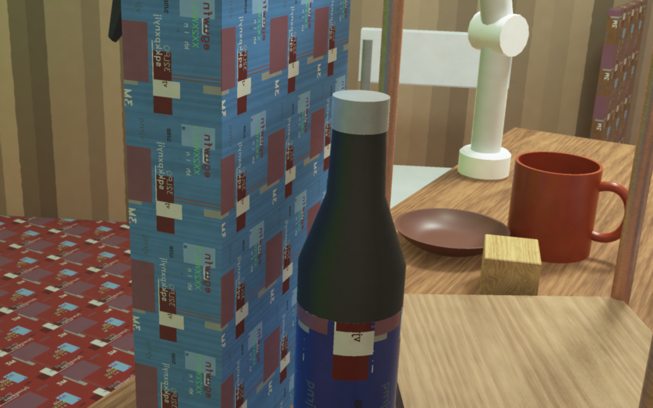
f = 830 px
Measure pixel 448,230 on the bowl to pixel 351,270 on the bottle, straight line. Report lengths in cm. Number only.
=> 47.8
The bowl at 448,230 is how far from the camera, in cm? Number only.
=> 89.3
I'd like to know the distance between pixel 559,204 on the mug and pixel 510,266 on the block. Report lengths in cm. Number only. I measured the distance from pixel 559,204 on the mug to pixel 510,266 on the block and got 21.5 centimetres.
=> 21.5
